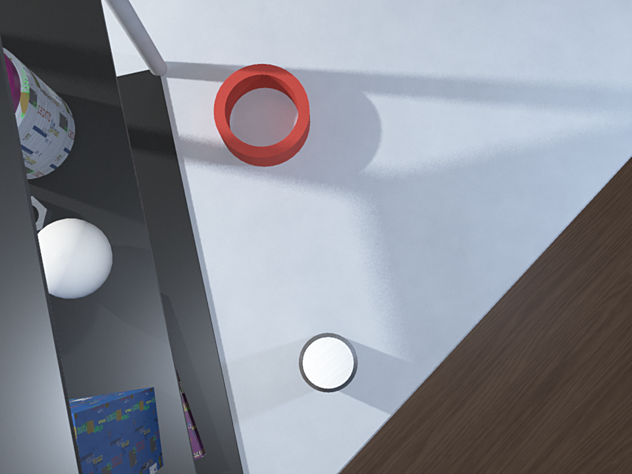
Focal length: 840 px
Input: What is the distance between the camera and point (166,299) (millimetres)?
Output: Approximately 880 mm
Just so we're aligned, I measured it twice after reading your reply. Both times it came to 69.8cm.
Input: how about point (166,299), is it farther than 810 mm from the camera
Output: No
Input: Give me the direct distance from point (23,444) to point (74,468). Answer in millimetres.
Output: Approximately 19 mm
